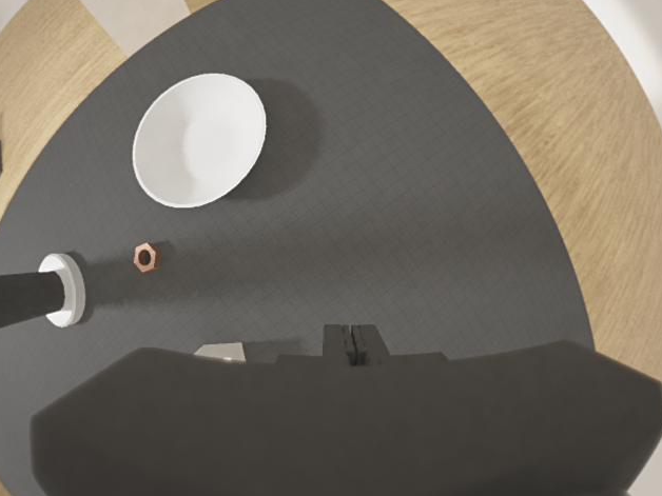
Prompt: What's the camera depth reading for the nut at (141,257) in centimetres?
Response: 23 centimeters

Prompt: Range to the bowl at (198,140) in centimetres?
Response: 23.9 centimeters

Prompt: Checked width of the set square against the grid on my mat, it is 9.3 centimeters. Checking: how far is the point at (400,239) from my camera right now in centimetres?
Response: 26 centimeters

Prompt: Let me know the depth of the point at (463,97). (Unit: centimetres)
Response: 27 centimeters

